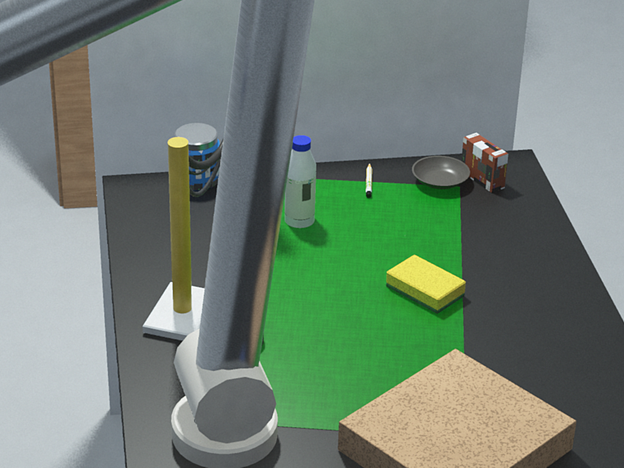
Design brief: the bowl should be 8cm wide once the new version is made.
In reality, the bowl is 10cm wide.
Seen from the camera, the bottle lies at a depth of 249cm.
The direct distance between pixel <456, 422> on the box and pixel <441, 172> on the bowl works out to 71cm.
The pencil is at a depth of 264cm.
